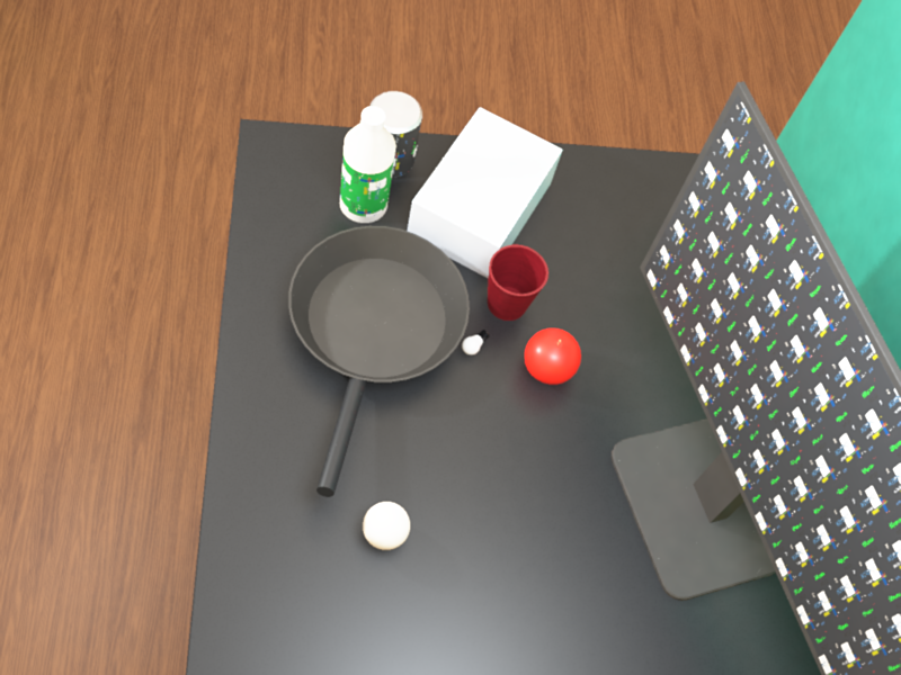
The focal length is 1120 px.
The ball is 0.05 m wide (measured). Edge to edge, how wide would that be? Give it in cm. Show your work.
Real size = 5.0 cm (given)
Answer: 5.0 cm
